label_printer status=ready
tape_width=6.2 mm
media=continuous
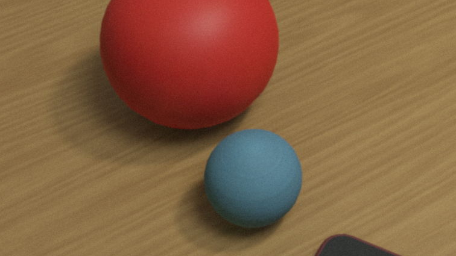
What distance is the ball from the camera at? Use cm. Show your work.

Physical size: about 3.9 cm
Endpoints: (204, 178), (301, 178)
Apparent size = 301 - 204 = 97 px
Focal length: about 970 px
Depth = focal length * physical size / apparent size = 970 * 3.9 / 97 = 39.0 cm
